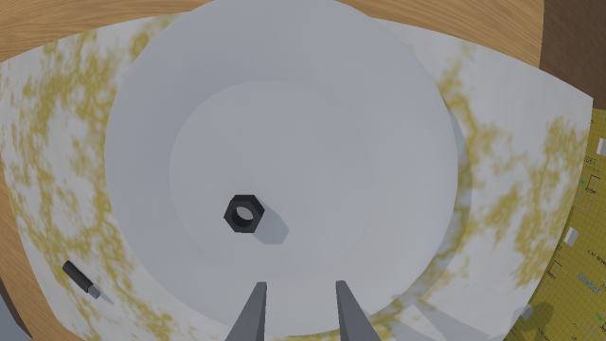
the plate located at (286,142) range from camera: 5.4 inches.
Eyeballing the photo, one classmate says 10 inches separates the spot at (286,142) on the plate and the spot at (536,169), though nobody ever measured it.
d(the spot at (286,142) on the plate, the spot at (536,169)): 6.9 inches.
